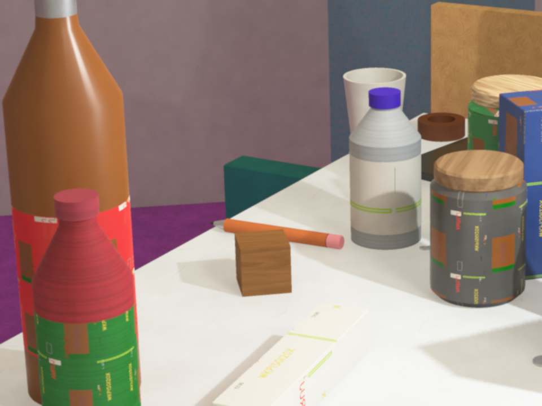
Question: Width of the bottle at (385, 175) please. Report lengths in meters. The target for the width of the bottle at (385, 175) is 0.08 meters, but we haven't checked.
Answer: 0.07 meters.

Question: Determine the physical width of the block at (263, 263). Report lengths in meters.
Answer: 0.05 meters.

